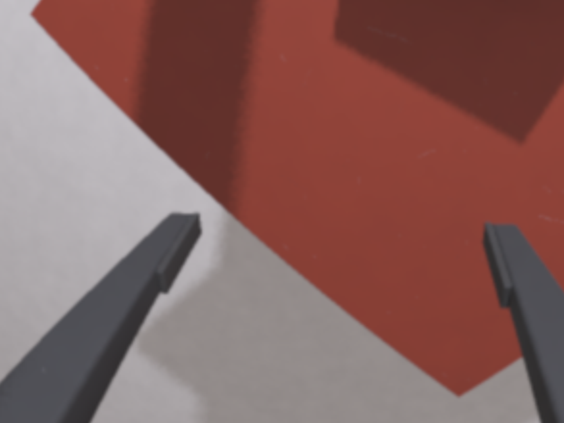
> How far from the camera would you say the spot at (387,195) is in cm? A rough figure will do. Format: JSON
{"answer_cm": 47}
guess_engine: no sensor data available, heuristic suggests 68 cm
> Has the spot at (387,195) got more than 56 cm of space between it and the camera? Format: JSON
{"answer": false}
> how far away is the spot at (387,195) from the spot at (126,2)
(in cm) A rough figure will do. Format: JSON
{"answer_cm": 27}
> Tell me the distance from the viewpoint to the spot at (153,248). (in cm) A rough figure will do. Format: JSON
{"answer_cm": 12}
